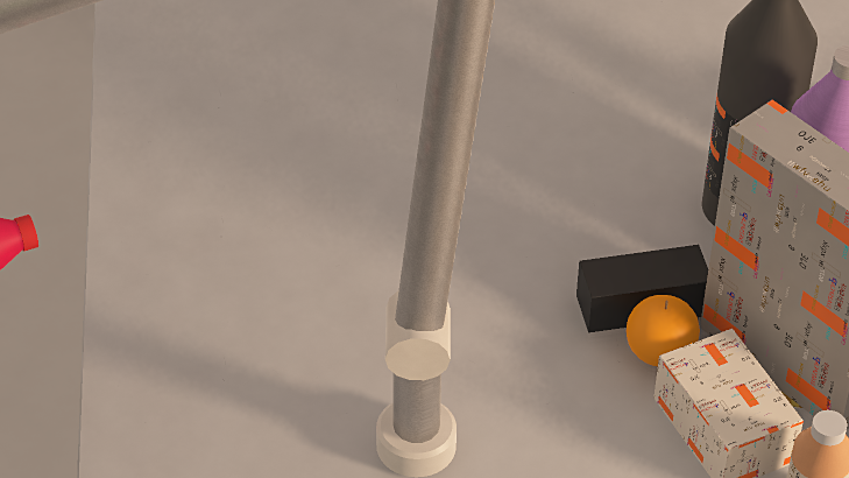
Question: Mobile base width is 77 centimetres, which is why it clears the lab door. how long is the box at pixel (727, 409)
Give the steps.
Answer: Depth ~ 216.5 cm
Opposite edges: (683, 346), (772, 470)
Apparent span = sqrt((772 - 683)**2 + (470 - 346)**2) = 153 px
Focal length ~ 2320 px
Actual span = depth * apparent span / focal length = 216.5 * 153 / 2320 = 14.3 cm
